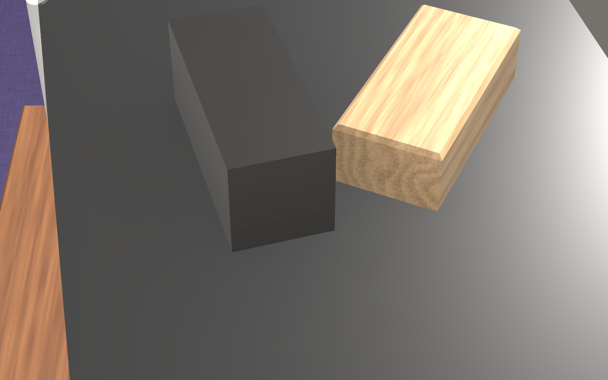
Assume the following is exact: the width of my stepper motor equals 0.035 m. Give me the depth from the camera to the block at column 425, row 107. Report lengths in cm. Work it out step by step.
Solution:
Real span ≈ 4.0 cm
Opposite edges: (372, 73), (480, 135)
Span in the image = √((480 − 372)² + (135 − 73)²) = 125 px
Focal length ≈ 1240 px
Depth = focal length × real span / span in the image = 1240 × 4.0 / 125 = 39.7 cm
